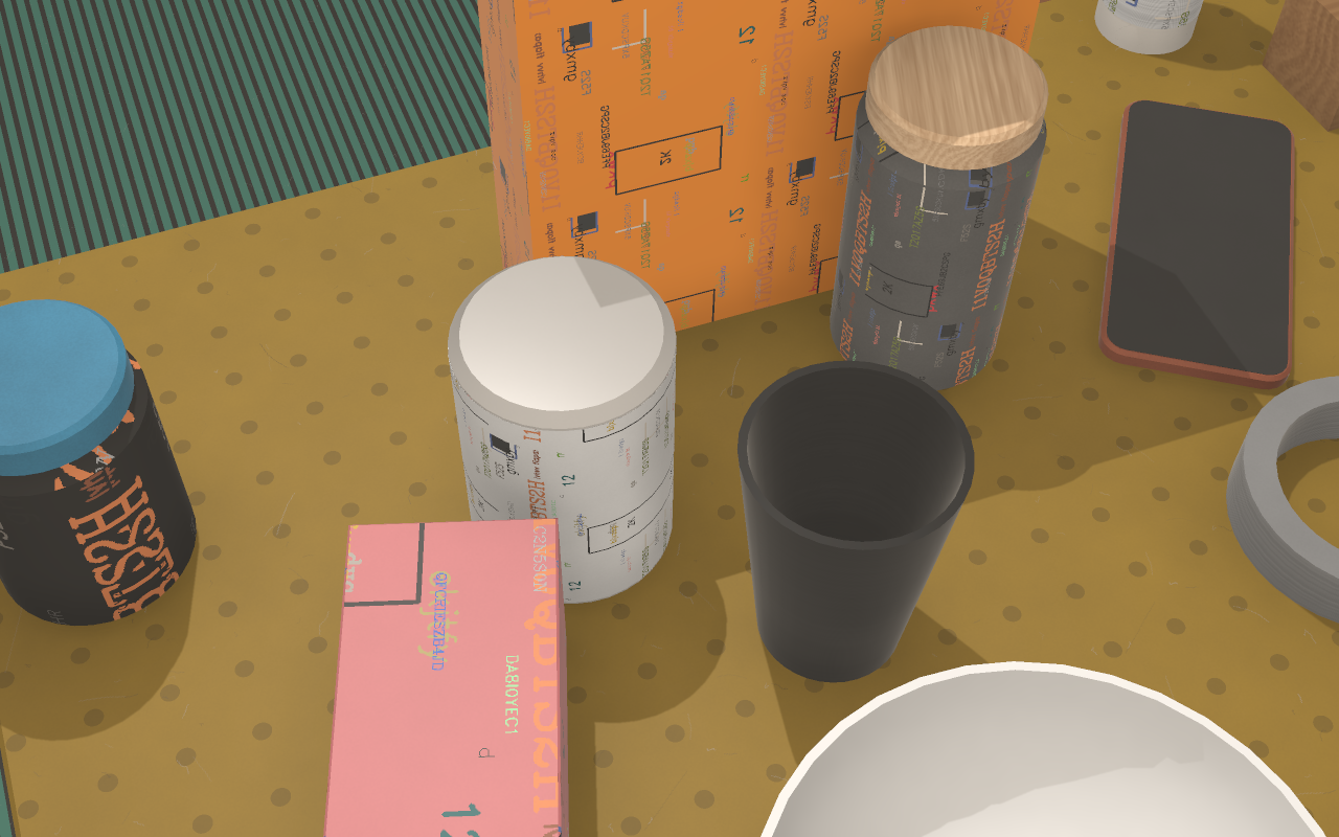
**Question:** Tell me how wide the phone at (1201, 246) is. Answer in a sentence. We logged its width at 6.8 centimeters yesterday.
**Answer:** The phone at (1201, 246) has a width of 6.8 centimeters.

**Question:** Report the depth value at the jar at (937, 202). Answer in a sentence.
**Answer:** The distance from the camera to the jar at (937, 202) is 53 centimeters.

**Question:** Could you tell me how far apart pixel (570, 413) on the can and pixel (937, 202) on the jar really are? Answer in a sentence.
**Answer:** A straight line from pixel (570, 413) on the can to pixel (937, 202) on the jar would be 13.9 centimeters long.

